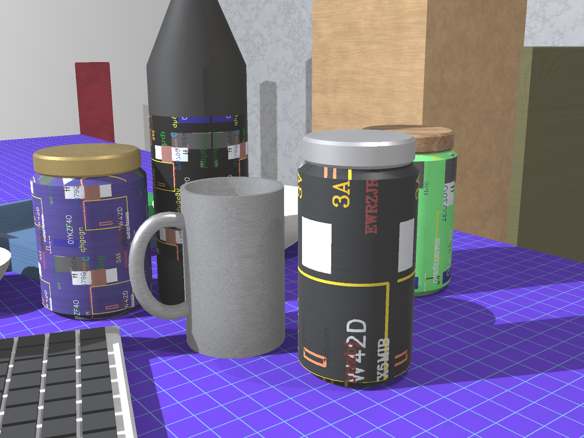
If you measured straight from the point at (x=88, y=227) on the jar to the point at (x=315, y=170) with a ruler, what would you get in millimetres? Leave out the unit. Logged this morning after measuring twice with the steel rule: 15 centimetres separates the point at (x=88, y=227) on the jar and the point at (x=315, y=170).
150

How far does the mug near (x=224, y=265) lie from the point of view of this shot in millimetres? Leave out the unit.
333

